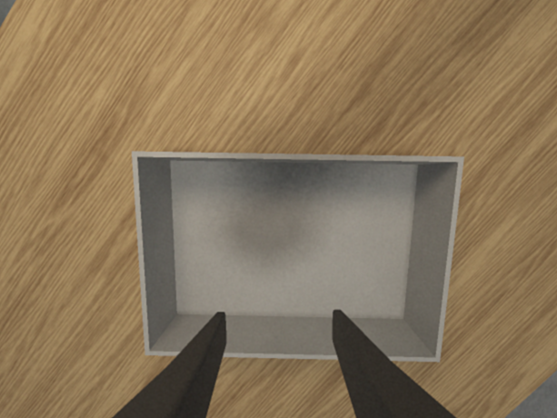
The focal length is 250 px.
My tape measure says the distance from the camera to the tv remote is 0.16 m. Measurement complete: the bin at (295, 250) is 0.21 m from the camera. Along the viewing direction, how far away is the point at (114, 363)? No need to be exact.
The depth is 0.23 m.

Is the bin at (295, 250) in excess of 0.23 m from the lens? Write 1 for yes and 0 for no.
0

